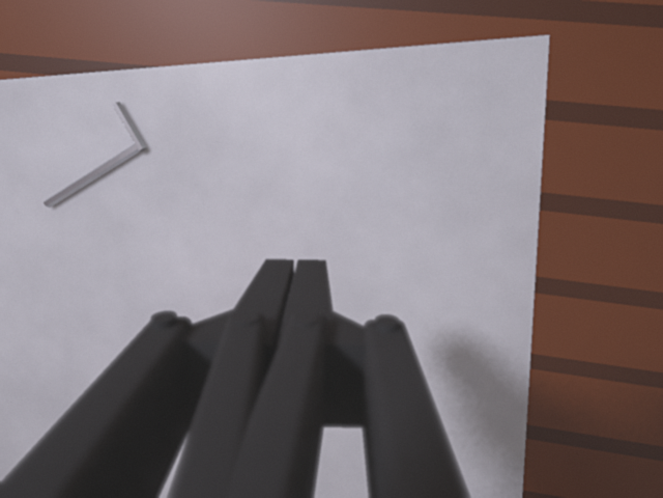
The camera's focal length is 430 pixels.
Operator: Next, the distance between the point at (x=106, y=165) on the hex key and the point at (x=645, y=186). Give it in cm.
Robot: approx. 27.3 centimeters
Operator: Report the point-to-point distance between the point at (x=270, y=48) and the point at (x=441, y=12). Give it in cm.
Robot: approx. 8.3 centimeters
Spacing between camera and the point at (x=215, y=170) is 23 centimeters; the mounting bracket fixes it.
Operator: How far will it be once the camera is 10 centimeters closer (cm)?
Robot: 13 centimeters
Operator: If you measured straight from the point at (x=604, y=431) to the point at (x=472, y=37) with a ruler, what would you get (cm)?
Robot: approx. 21.9 centimeters
